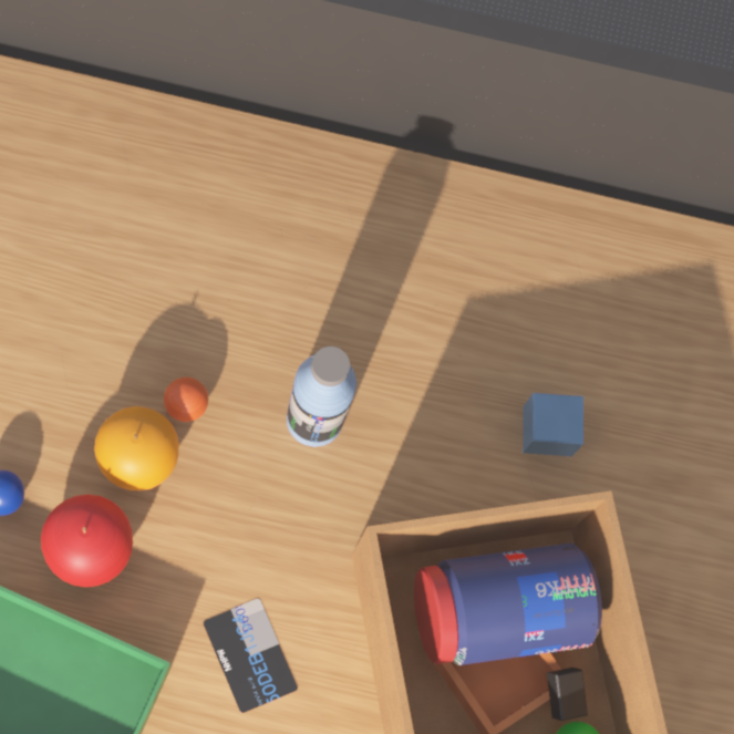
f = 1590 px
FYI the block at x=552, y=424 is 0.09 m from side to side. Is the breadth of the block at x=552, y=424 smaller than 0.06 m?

No.

